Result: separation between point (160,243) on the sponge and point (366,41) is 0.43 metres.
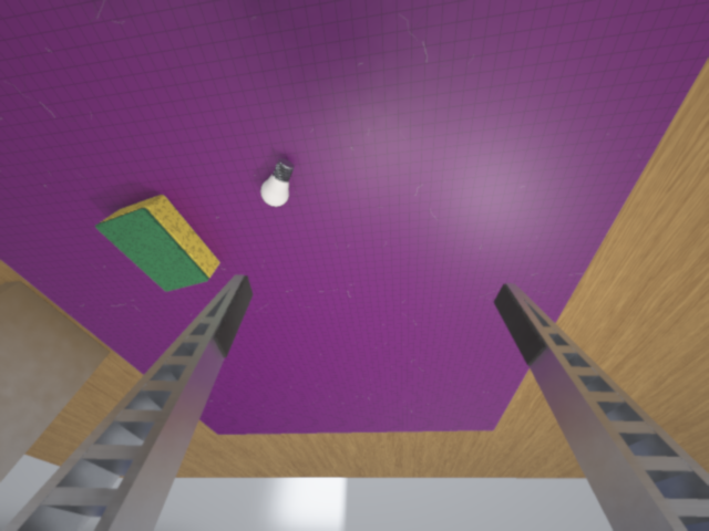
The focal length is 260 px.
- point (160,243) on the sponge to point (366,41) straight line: 0.43 metres
